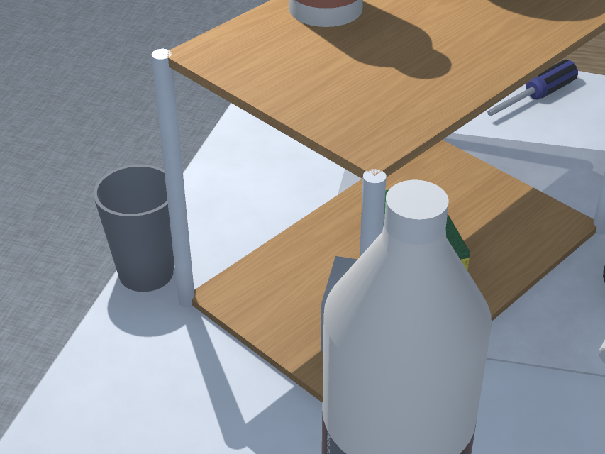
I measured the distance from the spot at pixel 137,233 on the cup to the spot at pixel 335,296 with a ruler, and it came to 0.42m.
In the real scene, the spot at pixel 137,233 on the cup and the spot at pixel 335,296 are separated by 0.42m, point to point.
